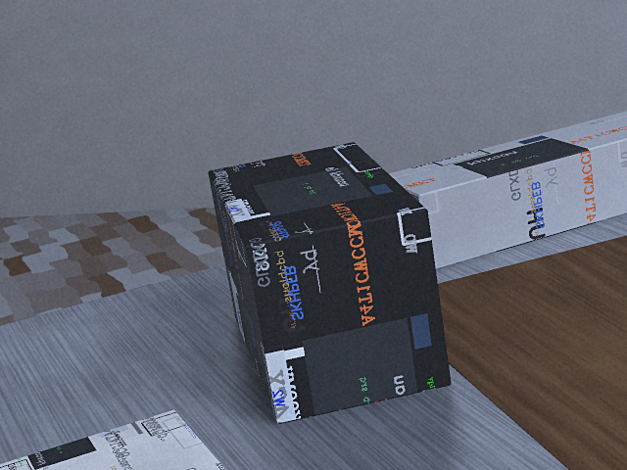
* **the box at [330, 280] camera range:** 0.477 metres
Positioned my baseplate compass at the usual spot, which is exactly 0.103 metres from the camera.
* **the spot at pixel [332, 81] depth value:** 3.202 metres
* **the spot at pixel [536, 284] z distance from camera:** 0.584 metres
